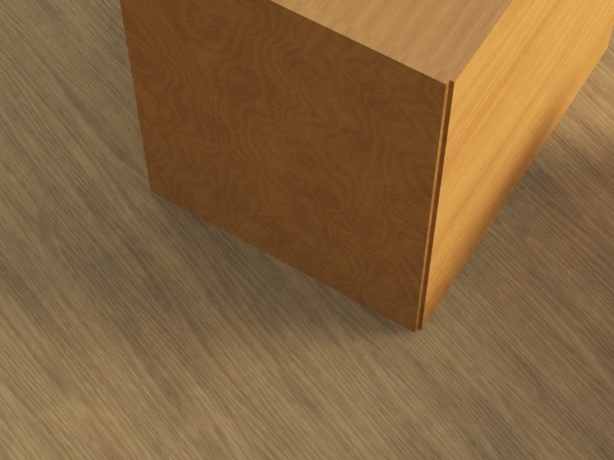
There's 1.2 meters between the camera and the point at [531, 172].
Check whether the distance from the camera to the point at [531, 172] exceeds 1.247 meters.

No

